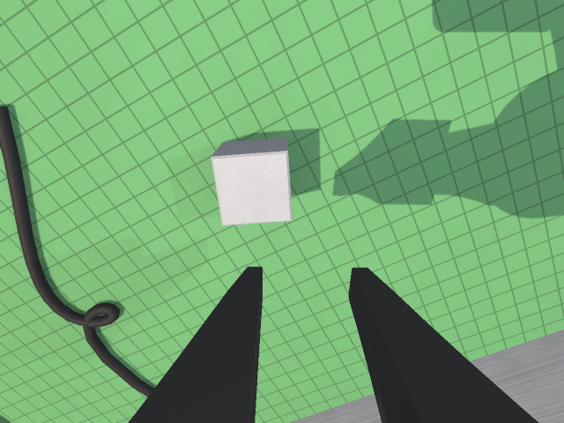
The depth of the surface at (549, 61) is 5.7 in.
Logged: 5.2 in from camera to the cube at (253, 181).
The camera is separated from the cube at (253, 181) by 5.2 in.
